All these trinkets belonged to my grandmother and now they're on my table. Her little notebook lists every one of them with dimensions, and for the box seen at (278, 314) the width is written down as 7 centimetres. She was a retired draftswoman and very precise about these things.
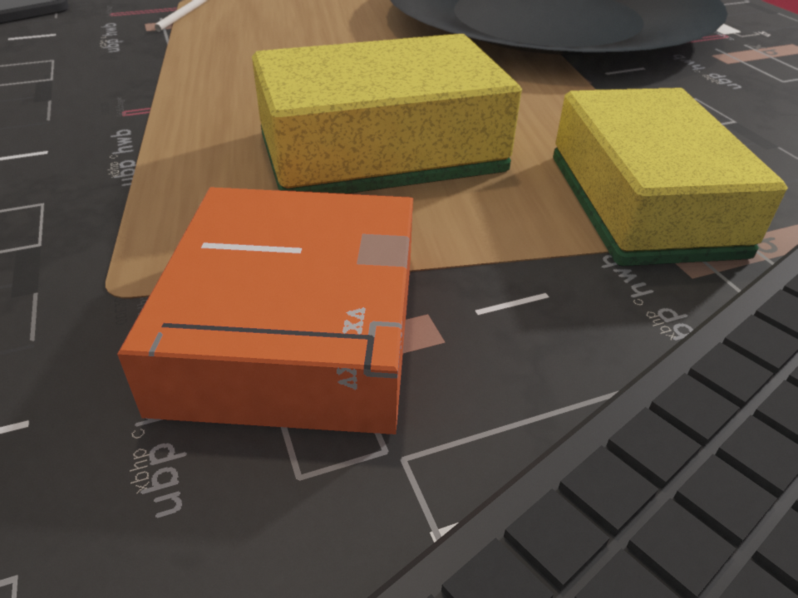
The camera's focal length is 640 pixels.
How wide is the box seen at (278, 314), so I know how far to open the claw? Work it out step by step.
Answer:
Physical span = 7.0 cm, as given
So the width is 7.0 cm.
